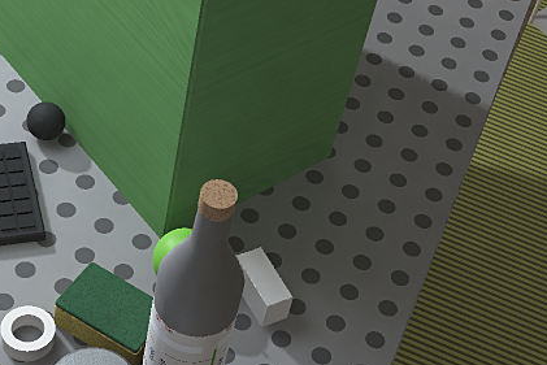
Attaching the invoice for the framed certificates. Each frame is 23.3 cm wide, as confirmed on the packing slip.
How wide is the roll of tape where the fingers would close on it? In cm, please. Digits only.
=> 5
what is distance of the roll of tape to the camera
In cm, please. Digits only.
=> 119.5
